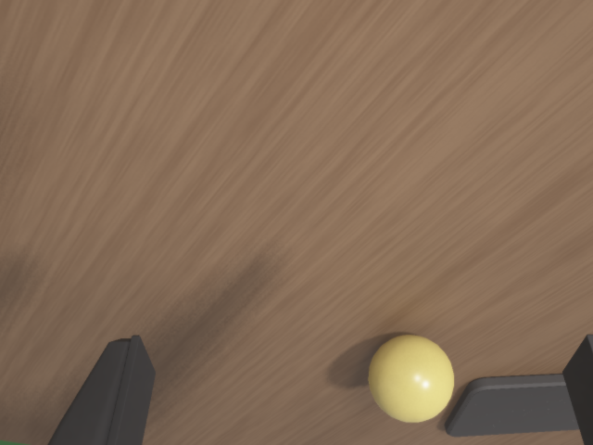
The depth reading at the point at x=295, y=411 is 36.6 cm.
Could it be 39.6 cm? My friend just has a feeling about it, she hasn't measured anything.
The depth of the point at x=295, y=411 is 36.6 cm.
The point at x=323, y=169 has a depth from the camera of 21.5 cm.
